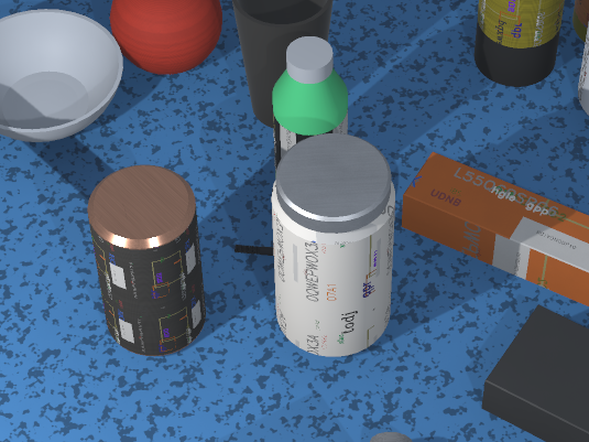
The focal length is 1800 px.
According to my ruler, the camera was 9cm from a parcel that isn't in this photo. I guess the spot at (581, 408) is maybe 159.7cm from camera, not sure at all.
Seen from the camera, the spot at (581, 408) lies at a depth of 110.5cm.
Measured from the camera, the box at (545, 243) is 118.2cm away.
